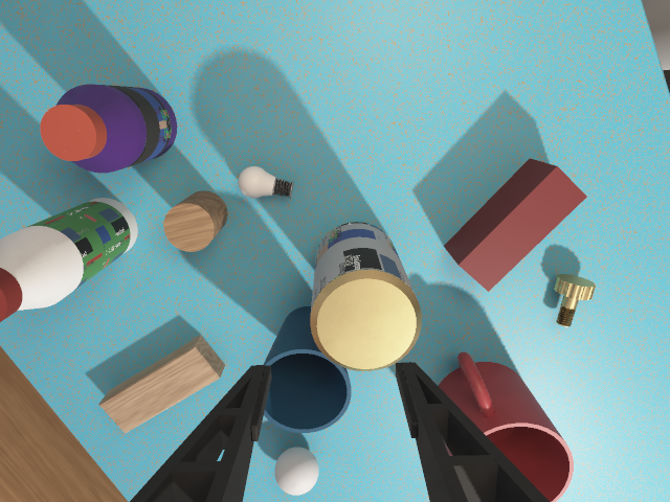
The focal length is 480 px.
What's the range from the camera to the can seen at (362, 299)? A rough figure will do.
Roughly 28cm
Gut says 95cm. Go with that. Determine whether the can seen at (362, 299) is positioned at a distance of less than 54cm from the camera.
Yes
